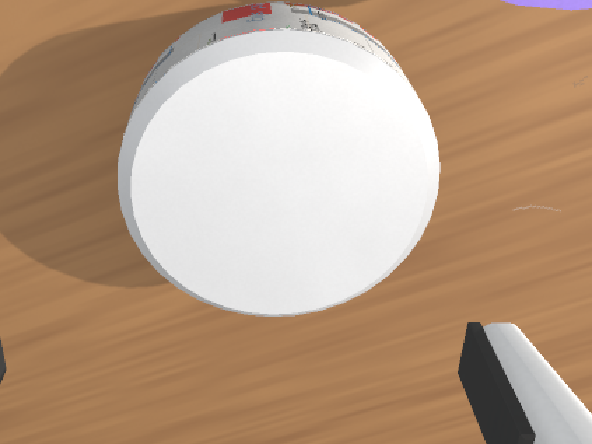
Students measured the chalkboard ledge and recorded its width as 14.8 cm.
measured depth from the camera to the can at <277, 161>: 17.9 cm
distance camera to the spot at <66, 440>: 27.3 cm
